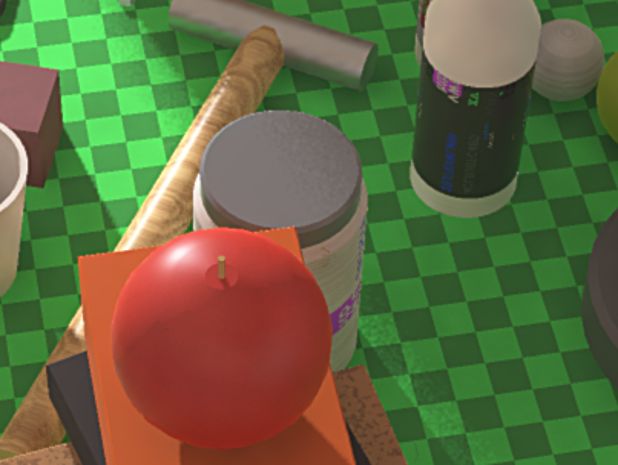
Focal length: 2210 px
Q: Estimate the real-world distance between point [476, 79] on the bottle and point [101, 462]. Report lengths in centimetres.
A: Around 27.5 cm
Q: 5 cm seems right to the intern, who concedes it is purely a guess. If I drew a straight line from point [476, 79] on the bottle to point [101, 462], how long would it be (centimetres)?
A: Around 27.5 cm
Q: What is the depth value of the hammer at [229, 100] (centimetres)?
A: Around 112.9 cm
